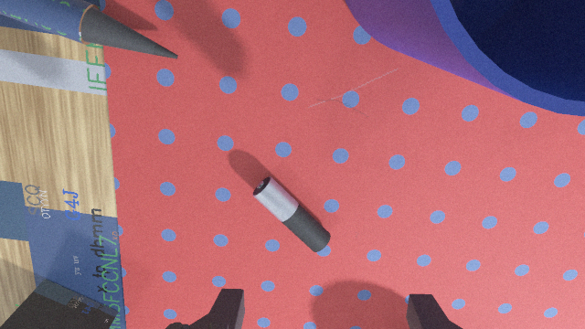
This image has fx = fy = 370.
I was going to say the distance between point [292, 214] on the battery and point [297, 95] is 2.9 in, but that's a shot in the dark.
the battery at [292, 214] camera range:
7.8 in
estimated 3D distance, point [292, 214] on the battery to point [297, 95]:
2.5 in
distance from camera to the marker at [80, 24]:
6.2 in
